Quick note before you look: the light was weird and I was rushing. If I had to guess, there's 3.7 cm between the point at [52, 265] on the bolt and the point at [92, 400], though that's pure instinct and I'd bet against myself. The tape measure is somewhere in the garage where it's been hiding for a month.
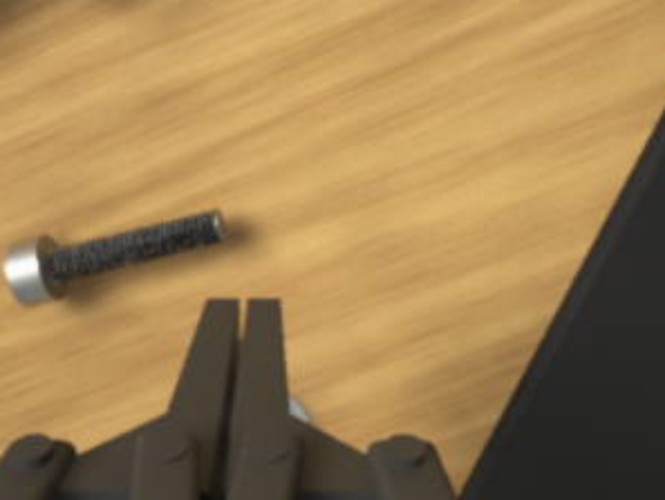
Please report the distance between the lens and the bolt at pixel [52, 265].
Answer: Approx. 19.2 cm
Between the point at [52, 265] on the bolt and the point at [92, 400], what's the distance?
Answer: Approx. 4.1 cm
